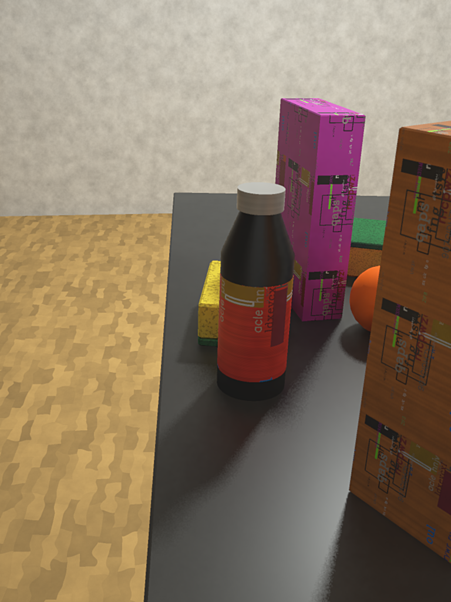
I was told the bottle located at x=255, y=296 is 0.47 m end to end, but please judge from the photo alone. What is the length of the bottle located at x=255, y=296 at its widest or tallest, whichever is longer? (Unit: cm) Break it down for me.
Distance ≈ 42.3 cm
Edges: (250, 400), (261, 182)
Size in the image = √((261 - 250)² + (400 - 182)²) = 218 px
Focal length ≈ 650 px
Physical size = distance × size in the image / focal length = 42.3 × 218 / 650 = 14.2 cm
